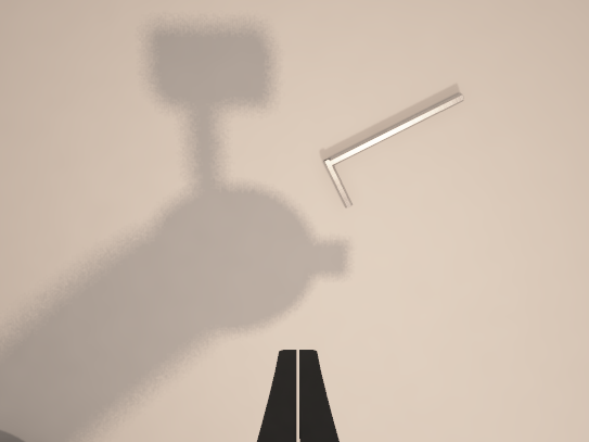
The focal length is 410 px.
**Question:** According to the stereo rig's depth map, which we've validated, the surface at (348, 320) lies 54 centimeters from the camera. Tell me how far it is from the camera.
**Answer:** In camera coordinates, the surface at (348, 320) has a depth of 54 centimeters.

